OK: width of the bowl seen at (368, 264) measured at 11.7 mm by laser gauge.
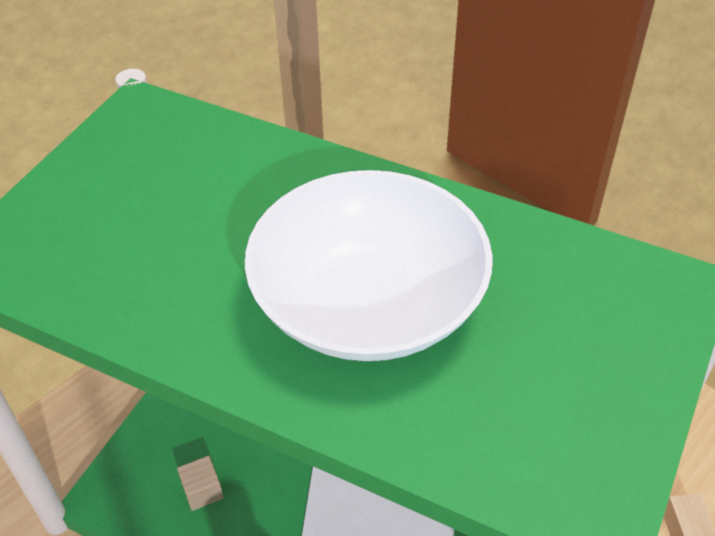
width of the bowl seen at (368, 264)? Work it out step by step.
11.7 mm can't be right, so I'll go by the picture.
Depth ≈ 43.6 cm
Edges: (245, 258), (490, 273)
Apparent size = √((490 − 245)² + (273 − 258)²) = 245 px
Focal length ≈ 910 px
True size = depth × apparent size ÷ focal length = 43.6 × 245 ÷ 910 = 11.7 cm
